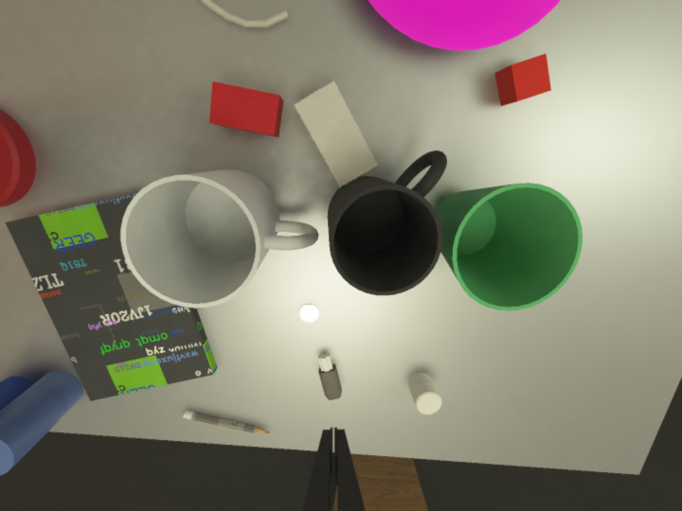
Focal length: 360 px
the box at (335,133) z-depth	28 centimetres
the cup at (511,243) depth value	31 centimetres
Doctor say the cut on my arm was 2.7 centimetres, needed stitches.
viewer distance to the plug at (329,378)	36 centimetres
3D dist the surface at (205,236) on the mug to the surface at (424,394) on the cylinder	26 centimetres
